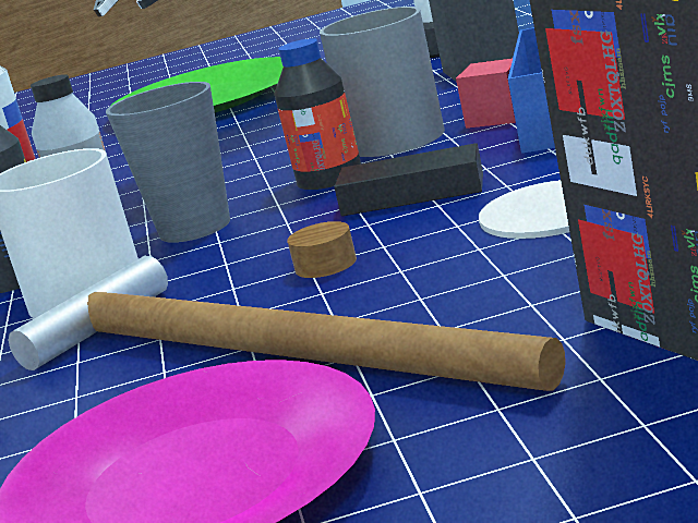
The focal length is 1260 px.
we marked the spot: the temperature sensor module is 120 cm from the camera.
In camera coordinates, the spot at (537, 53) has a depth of 107 cm.
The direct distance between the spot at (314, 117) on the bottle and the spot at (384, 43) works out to 9 cm.
